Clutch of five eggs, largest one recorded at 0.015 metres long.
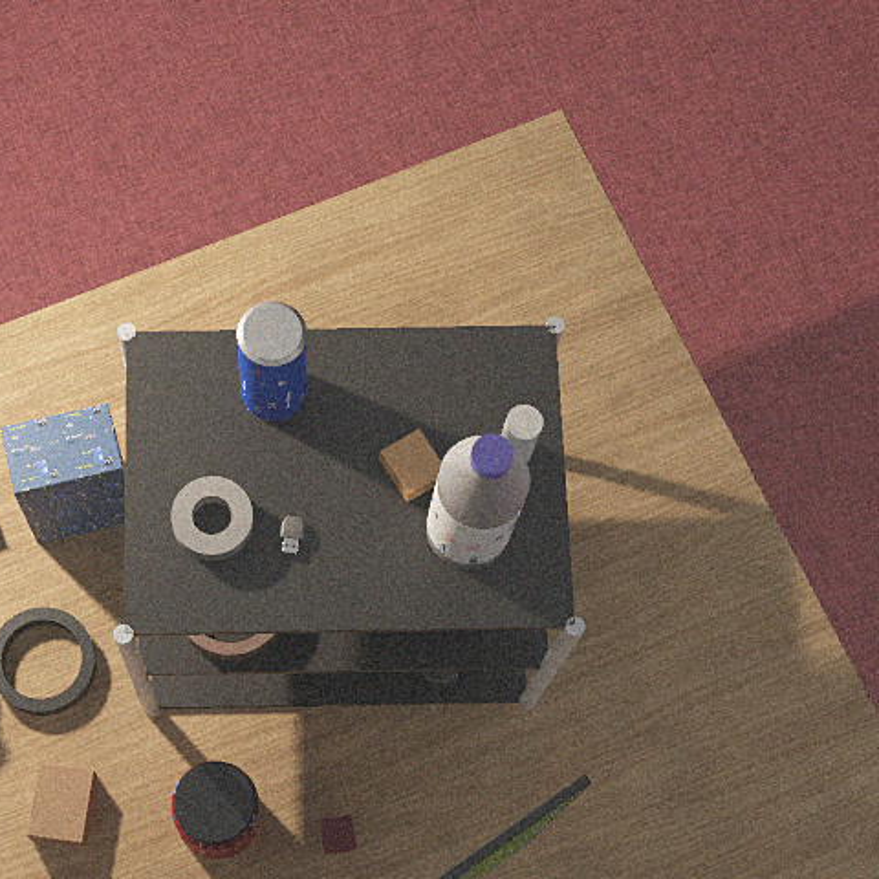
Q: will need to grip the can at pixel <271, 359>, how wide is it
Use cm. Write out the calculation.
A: Depth ≈ 143.8 cm
Endpoints: (238, 360), (304, 360)
Apparent size = 304 − 238 = 66 px
Focal length ≈ 1900 px
Real size = depth × apparent size / focal length = 143.8 × 66 / 1900 = 5.0 cm
